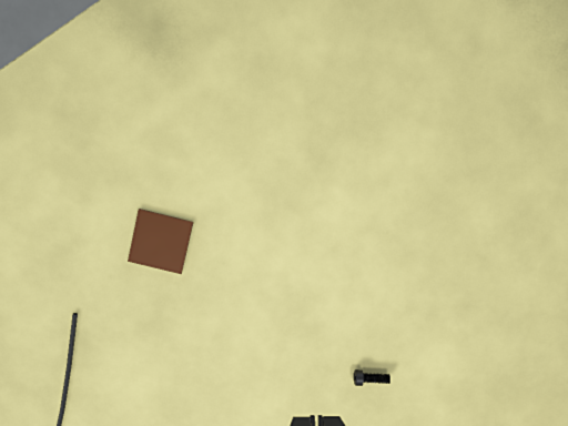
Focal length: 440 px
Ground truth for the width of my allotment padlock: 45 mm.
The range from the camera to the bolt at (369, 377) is 441 mm.
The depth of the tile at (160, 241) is 422 mm.
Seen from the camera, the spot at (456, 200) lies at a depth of 424 mm.
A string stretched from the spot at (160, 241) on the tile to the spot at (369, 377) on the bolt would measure 250 mm.
